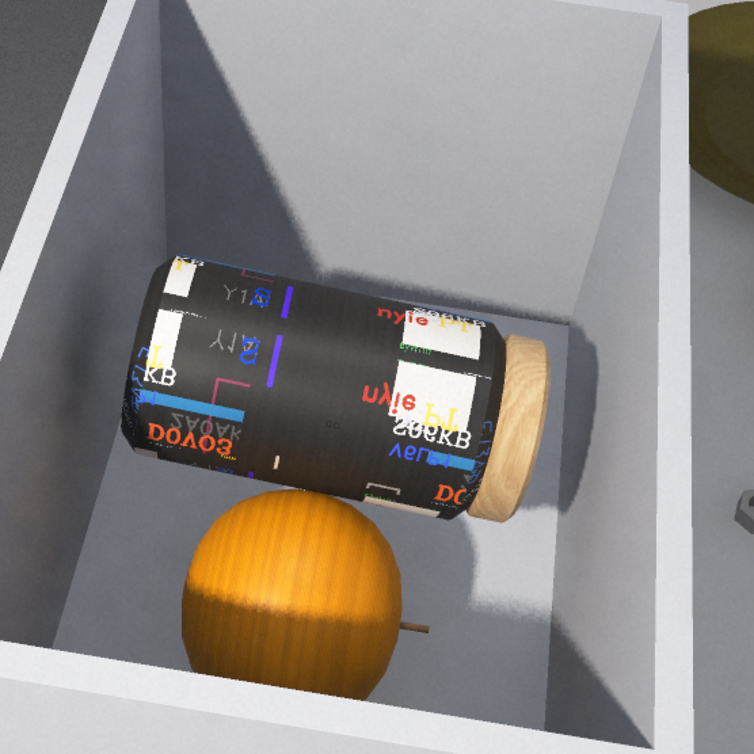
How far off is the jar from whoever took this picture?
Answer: 467 millimeters
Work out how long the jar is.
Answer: 134 millimeters
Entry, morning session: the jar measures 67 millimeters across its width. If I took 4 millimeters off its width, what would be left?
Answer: 63 millimeters
